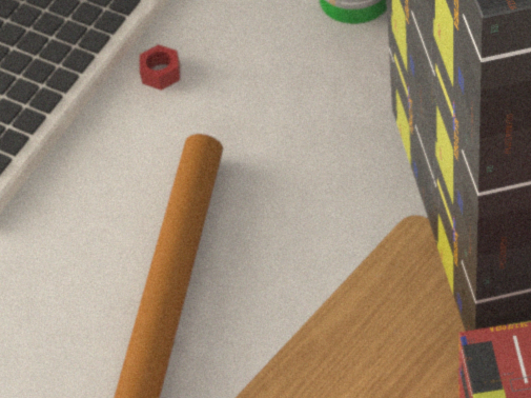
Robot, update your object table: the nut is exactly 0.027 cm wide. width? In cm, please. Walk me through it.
0.027 cm can't be right, so I'll go by the picture.
Distance from the camera ≈ 95.7 cm
Edge pixels: (139, 67), (179, 67)
Size in pixels = 179 - 139 = 40 px
Focal length ≈ 1450 px
True size = distance from the camera · size in pixels / focal length = 95.7 · 40 / 1450 = 2.6 cm
